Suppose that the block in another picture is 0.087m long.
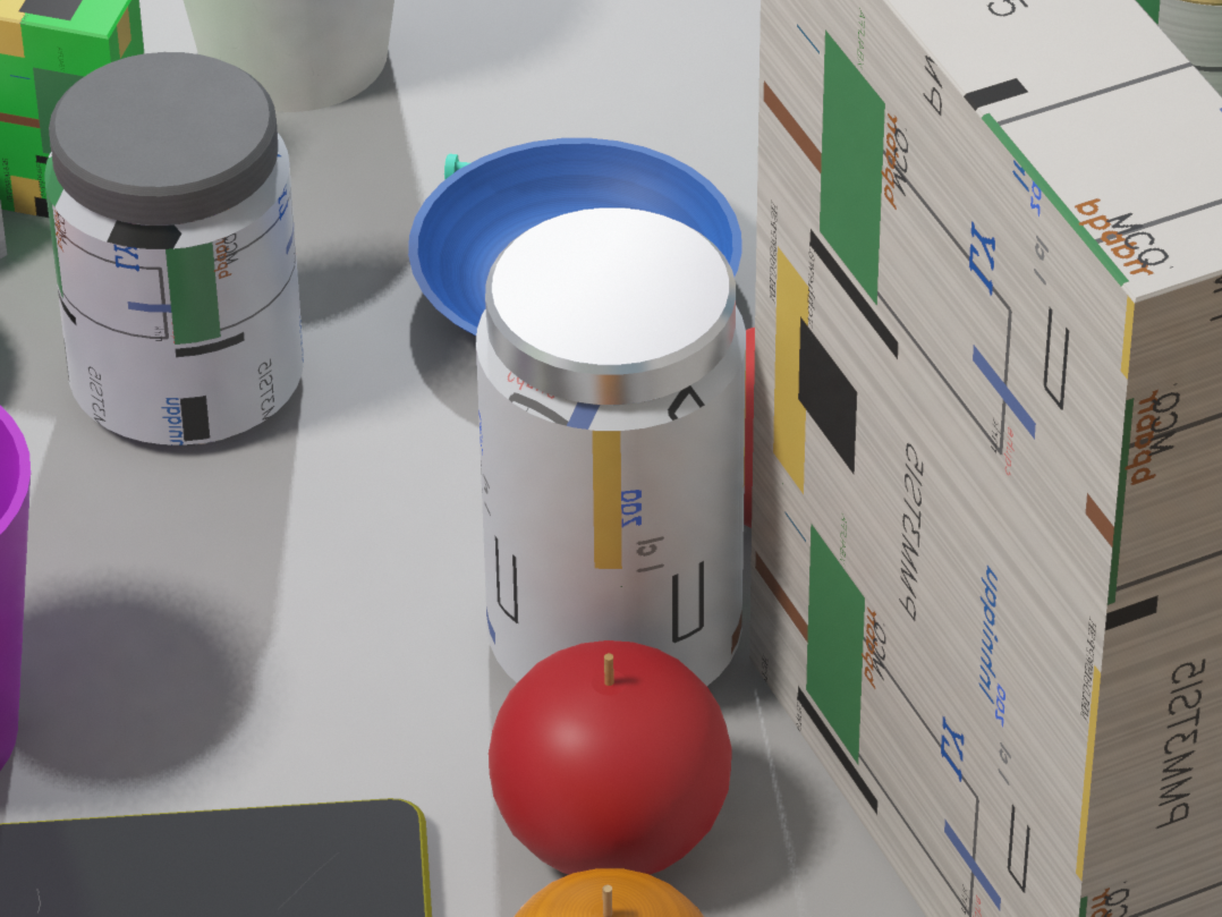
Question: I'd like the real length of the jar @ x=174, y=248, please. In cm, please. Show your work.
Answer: Distance from the camera ~ 141.7 cm
Opposite edges: (154, 53), (197, 443)
Apparent size = sqrt((197 - 154)**2 + (443 - 53)**2) = 392 px
Focal length ~ 4650 px
Physical size = distance from the camera * apparent size / focal length = 141.7 * 392 / 4650 = 11.9 cm
